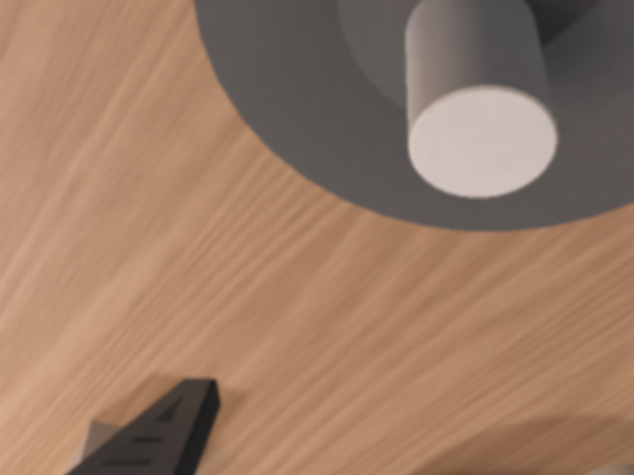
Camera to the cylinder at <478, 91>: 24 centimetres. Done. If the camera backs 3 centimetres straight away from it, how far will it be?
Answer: That comes to 27 centimetres.
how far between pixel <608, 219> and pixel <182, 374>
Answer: Straight line: 24.8 centimetres.
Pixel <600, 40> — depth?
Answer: 29.2 centimetres.
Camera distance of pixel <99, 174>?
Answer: That's 36.6 centimetres.
